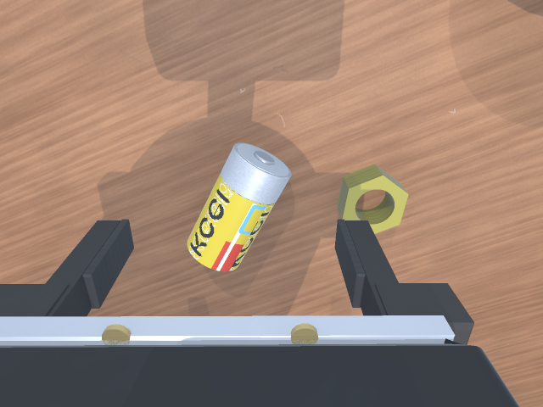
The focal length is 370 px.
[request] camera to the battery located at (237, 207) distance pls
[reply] approximately 0.145 metres
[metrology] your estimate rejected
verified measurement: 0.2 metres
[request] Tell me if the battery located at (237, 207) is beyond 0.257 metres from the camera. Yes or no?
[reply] no
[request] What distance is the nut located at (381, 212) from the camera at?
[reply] approximately 0.233 metres
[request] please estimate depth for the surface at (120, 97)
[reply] approximately 0.208 metres
